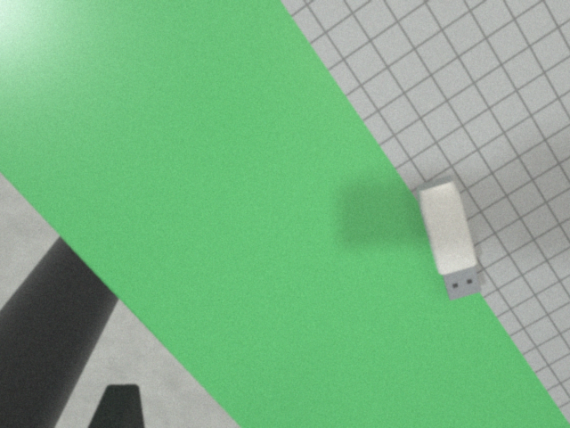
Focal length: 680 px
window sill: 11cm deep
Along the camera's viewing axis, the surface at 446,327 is 25.9cm out.
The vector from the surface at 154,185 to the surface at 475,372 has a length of 14.4cm.
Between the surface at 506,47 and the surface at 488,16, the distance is 1.2cm.
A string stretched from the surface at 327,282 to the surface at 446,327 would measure 5cm.
